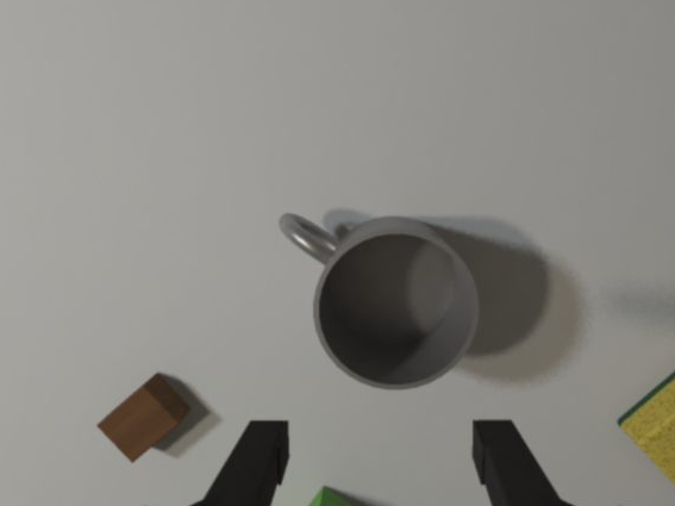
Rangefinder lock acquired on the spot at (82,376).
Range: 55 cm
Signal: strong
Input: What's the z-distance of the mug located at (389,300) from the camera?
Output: Approx. 51.9 cm.
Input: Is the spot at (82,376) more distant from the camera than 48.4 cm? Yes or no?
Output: Yes.
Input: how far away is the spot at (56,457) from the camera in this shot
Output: Approx. 56.2 cm.
